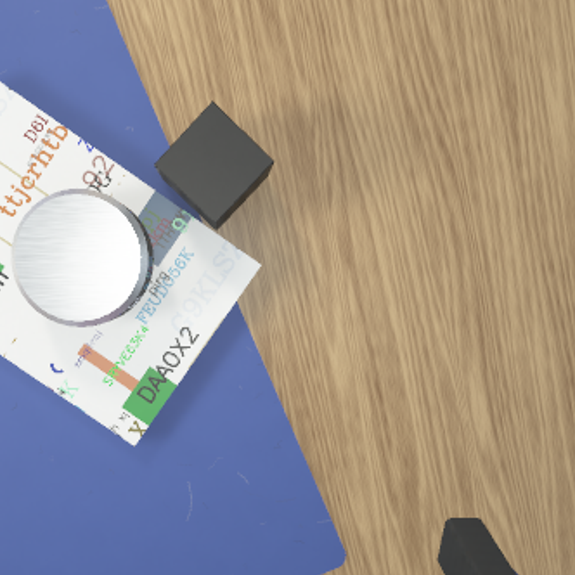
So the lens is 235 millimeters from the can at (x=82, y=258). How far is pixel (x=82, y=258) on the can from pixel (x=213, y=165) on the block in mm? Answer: 71
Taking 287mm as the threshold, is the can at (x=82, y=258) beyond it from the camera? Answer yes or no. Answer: no
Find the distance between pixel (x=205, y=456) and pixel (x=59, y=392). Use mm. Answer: 81
